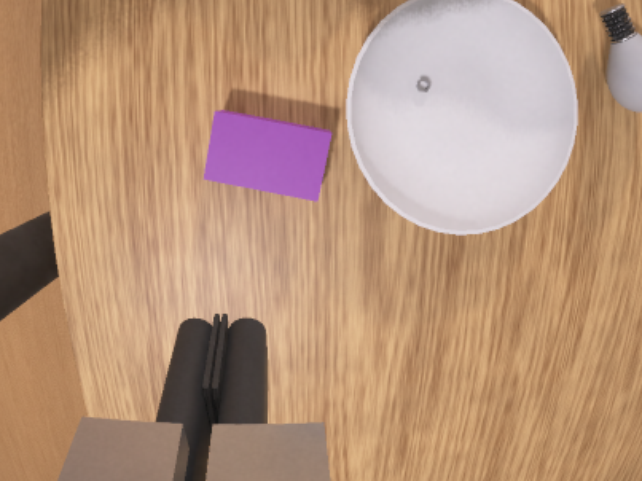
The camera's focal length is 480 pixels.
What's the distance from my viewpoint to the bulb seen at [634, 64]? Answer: 292 mm
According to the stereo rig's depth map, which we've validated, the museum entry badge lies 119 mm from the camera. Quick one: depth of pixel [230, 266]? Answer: 381 mm
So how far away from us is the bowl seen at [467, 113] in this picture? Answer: 345 mm
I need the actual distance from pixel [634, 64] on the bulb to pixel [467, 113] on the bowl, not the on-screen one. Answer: 143 mm
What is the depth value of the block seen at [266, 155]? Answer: 323 mm
